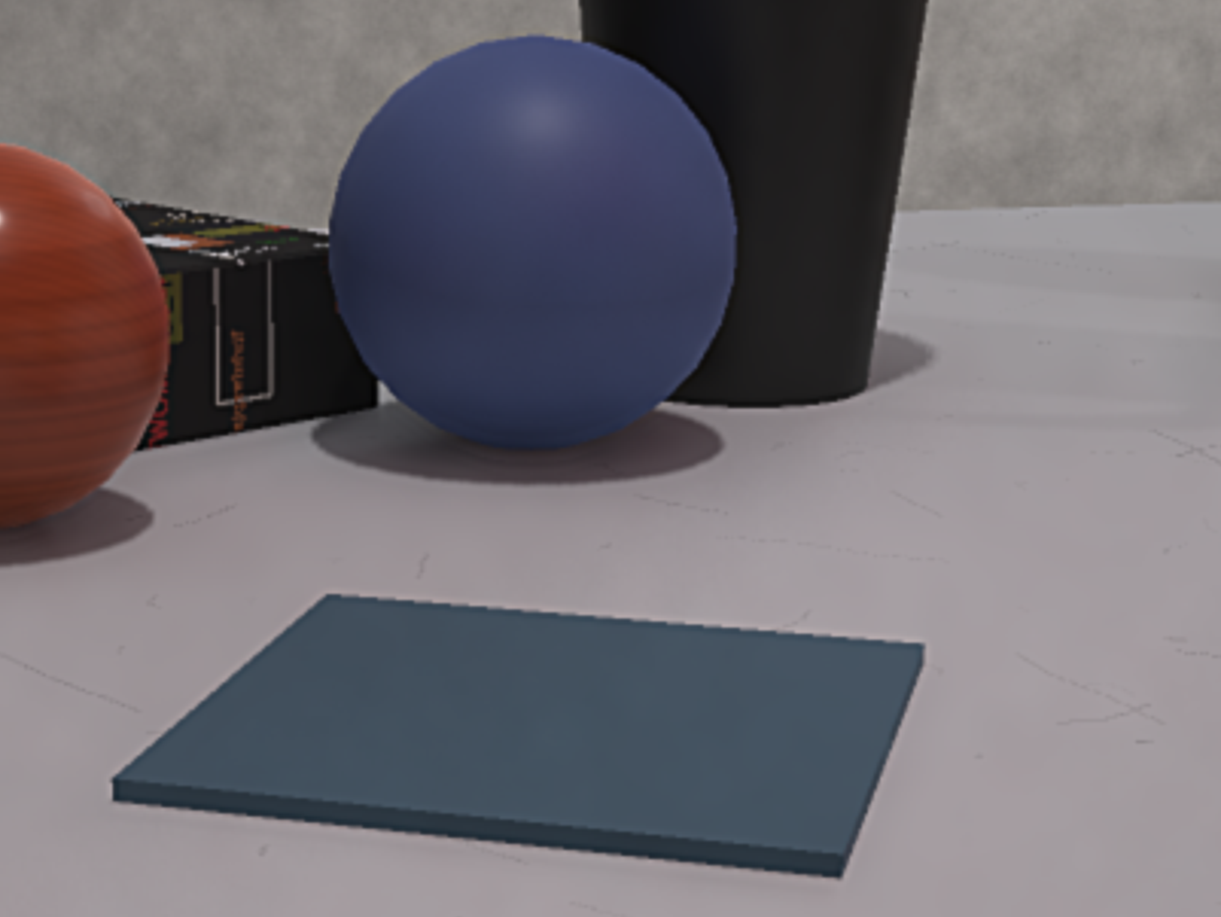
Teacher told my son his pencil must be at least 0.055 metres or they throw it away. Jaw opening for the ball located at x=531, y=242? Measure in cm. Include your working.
Distance from the camera ≈ 46.4 cm
Endpoints: (330, 243), (735, 243)
Apparent size = 735 − 330 = 405 px
Focal length ≈ 2880 px
True size = distance from the camera × apparent size / focal length = 46.4 × 405 / 2880 = 6.5 cm
